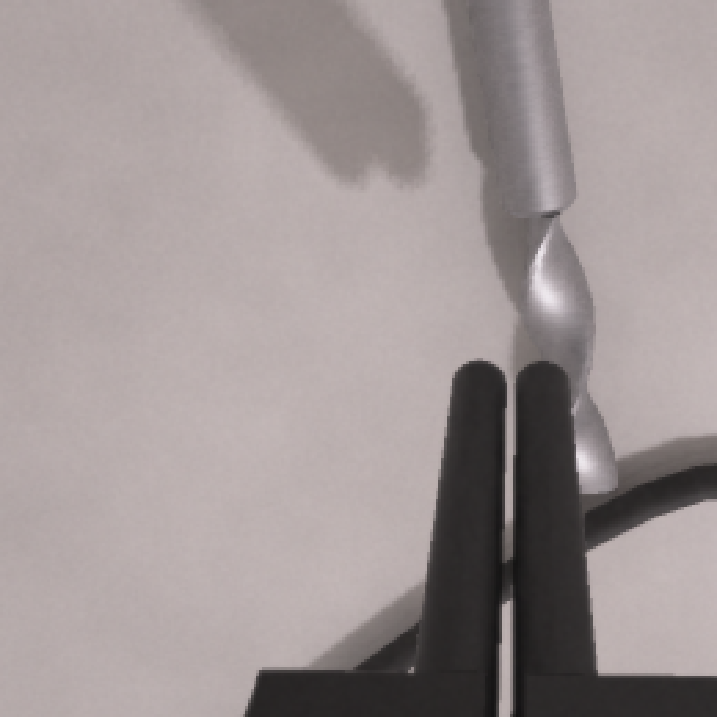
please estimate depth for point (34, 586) 0.182m
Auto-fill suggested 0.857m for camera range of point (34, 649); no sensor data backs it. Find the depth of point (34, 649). 0.189m
